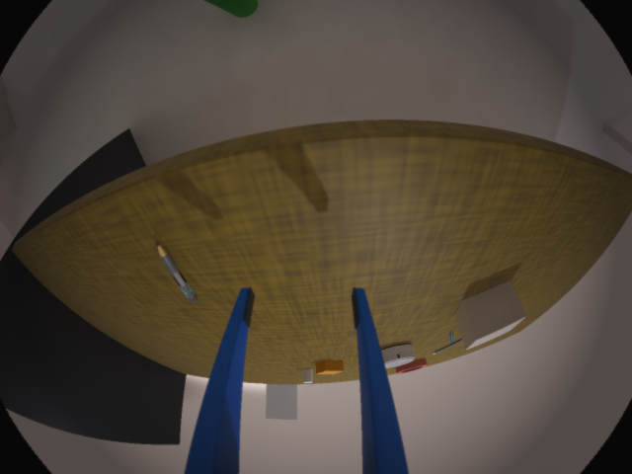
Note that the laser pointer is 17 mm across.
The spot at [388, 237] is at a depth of 161 mm.
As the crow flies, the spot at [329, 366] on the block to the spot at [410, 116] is 842 mm.
